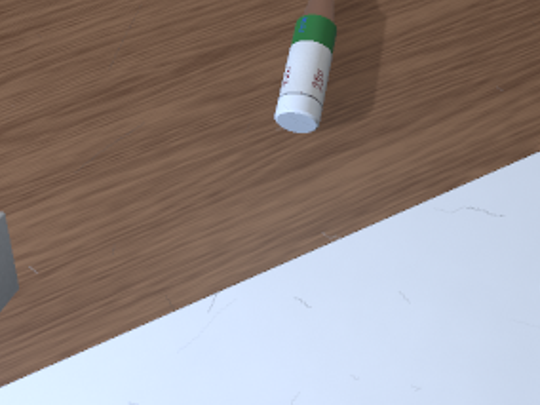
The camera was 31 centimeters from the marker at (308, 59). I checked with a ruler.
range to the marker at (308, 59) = 31 centimeters
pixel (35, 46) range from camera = 35 centimeters
